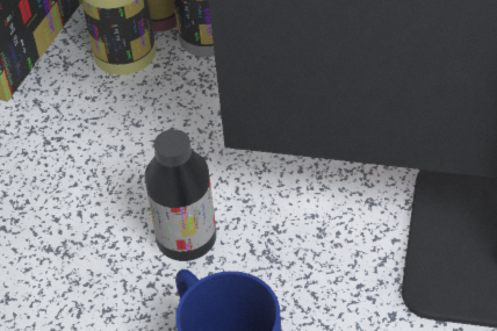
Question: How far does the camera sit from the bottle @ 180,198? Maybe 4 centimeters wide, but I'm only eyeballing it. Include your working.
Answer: True span ≈ 5.3 cm
Edges: (148, 200), (210, 189)
Span in pixels = √((210 − 148)² + (200 − 189)²) = 63 px
Focal length ≈ 1180 px
Distance = focal length × true span / span in pixels = 1180 × 5.3 / 63 = 99.3 cm
